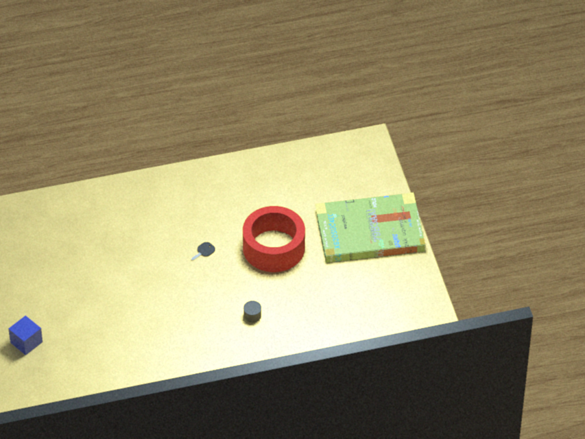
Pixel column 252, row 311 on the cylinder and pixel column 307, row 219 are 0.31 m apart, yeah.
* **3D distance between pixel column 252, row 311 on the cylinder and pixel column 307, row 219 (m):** 0.31
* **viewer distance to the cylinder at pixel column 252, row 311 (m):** 5.93
